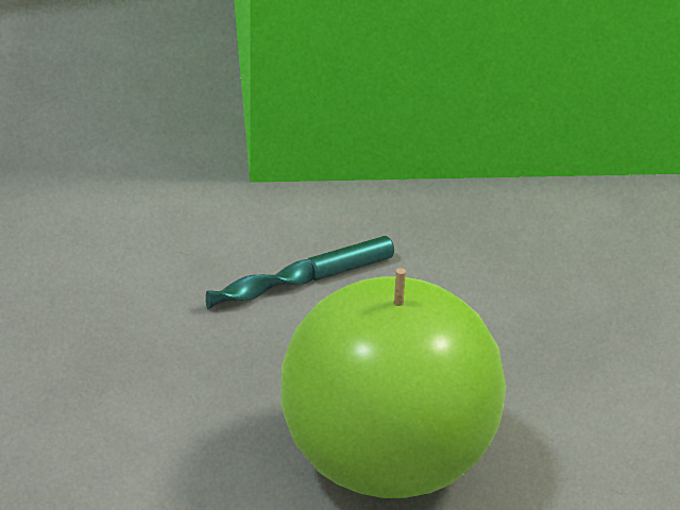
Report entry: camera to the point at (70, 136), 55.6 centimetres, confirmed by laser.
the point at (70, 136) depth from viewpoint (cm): 55.6
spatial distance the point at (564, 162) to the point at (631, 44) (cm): 5.1
